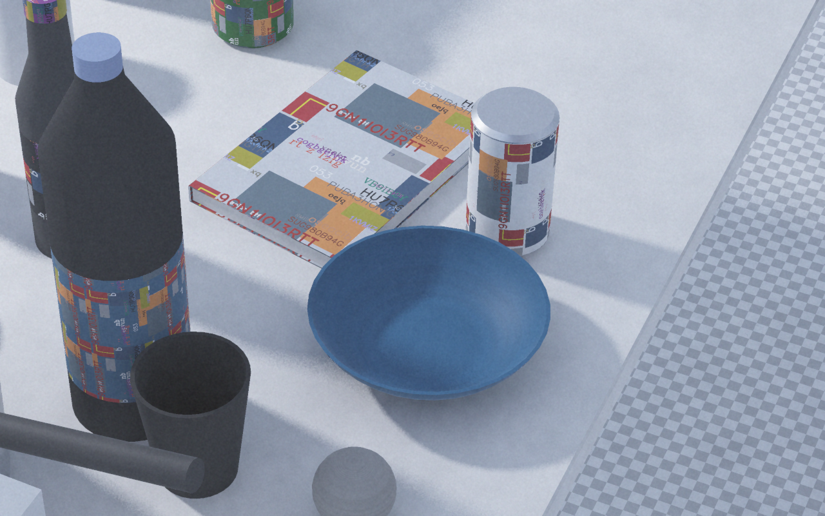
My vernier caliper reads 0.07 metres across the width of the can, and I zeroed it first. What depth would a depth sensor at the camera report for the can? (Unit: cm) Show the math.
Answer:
Actual size = 7.0 cm, as given
Endpoints: (468, 167), (554, 174)
Size in the image = √((554 − 468)² + (174 − 167)²) = 86 px
Focal length ≈ 2030 px
Distance from the camera = focal length × actual size ÷ size in the image = 2030 × 7.0 ÷ 86 = 165.2 cm
